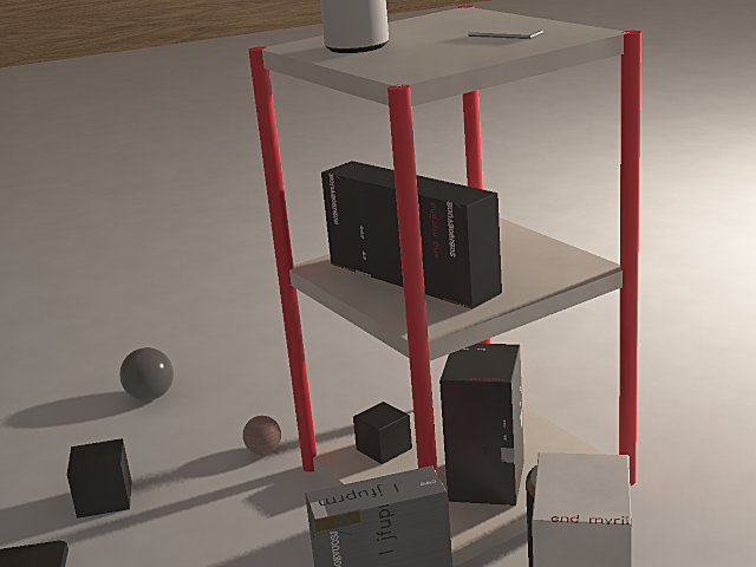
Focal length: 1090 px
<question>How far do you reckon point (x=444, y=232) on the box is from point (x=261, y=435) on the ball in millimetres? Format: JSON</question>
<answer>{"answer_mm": 342}</answer>
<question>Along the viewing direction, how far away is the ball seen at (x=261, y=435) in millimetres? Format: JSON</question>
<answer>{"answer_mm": 1109}</answer>
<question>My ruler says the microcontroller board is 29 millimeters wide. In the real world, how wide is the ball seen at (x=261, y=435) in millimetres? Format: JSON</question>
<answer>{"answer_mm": 38}</answer>
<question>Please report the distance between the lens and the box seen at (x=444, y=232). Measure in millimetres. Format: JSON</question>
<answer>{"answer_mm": 888}</answer>
